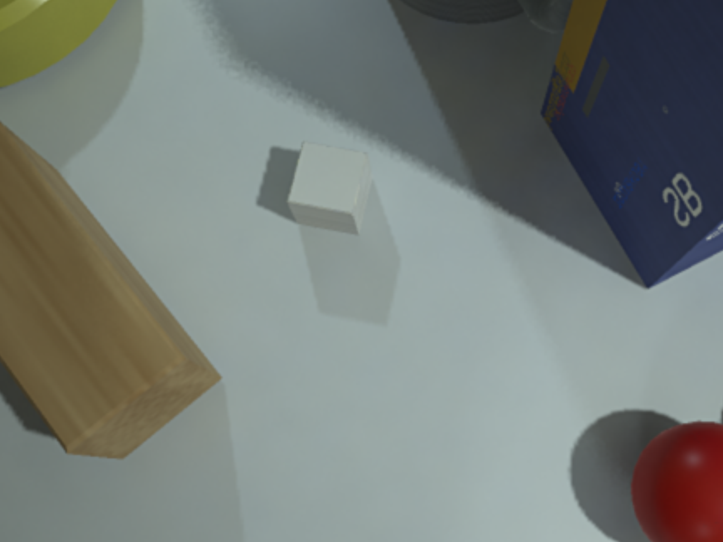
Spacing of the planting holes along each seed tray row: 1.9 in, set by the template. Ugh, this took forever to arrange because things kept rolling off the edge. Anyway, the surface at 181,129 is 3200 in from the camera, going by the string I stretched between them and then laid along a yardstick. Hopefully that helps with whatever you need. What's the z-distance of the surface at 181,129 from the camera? Roughly 11.6 in. The 3200 in figure must have the wrong number or unit.
